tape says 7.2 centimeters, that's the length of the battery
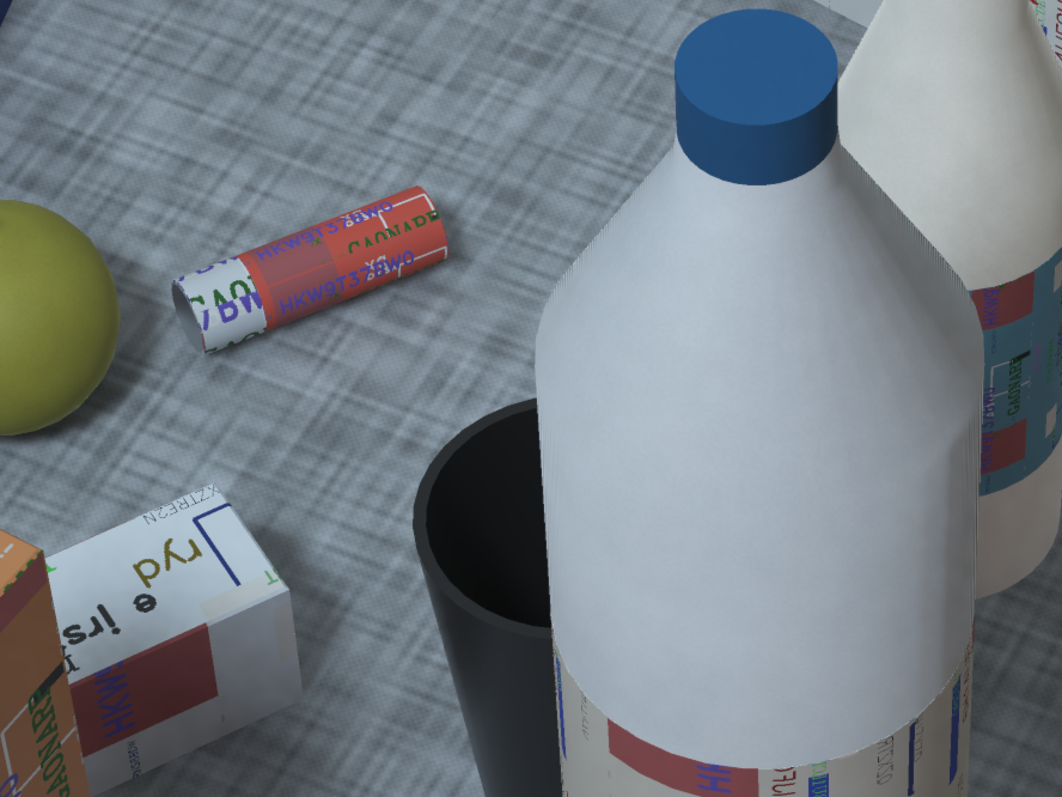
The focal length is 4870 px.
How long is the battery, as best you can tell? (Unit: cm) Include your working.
Physical size = 7.2 cm (as stated)
No estimate is needed, so the answer is 7.2 cm.
